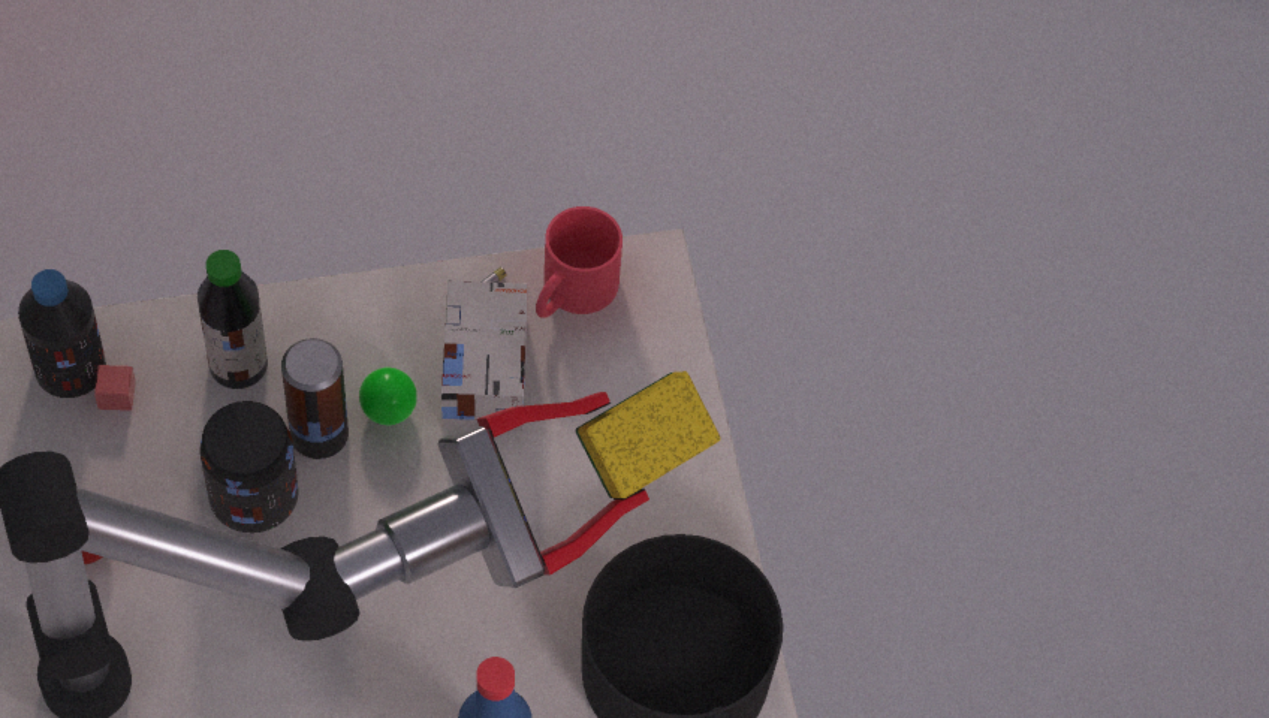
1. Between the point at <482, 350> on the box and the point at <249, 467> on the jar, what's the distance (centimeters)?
Roughly 25 centimeters.
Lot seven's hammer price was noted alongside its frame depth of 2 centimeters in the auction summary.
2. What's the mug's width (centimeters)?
7 centimeters wide.
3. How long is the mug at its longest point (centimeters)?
About 10 centimeters.
